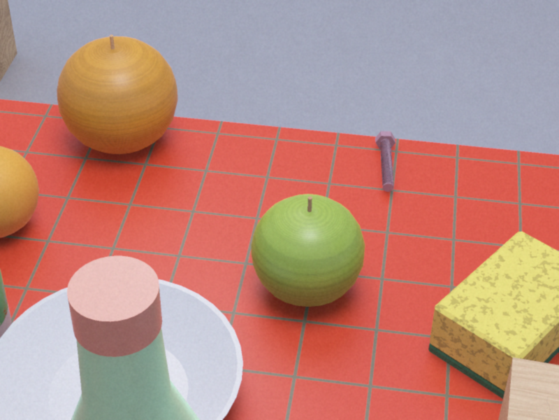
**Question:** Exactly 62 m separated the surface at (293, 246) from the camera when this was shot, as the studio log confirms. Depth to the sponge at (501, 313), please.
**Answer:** 61 centimetres

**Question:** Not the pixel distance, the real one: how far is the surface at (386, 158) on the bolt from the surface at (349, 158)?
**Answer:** 2.9 centimetres

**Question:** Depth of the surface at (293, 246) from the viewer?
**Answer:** Roughly 62.5 centimetres. The 62 m figure must have the wrong number or unit.

